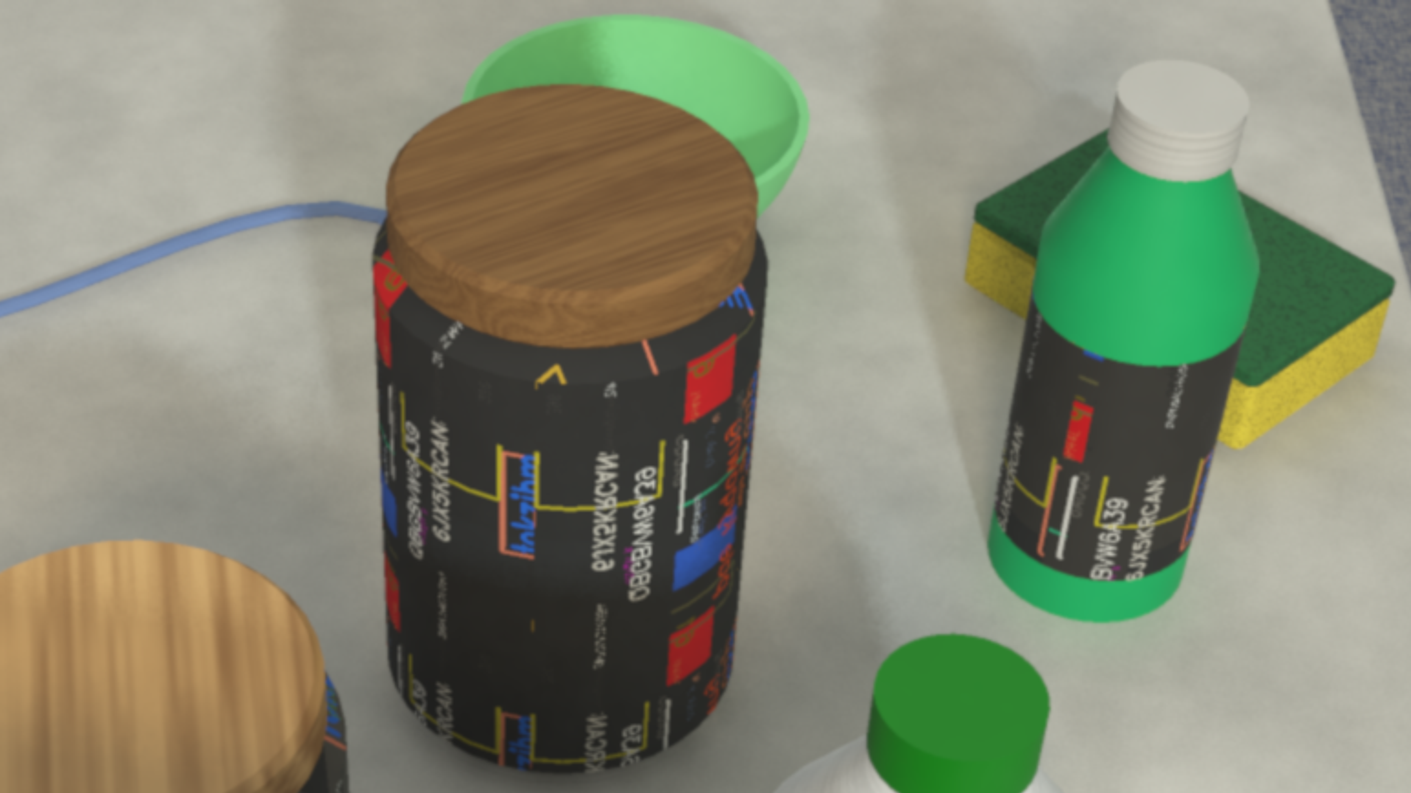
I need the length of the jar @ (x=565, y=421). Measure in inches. 6.3 inches or so.
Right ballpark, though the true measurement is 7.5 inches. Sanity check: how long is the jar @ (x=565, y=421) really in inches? No need to estimate: it's 7.5 inches.
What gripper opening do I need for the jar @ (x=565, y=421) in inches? 3.9 inches wide.
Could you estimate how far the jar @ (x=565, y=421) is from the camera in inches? 25.8 inches from the camera.
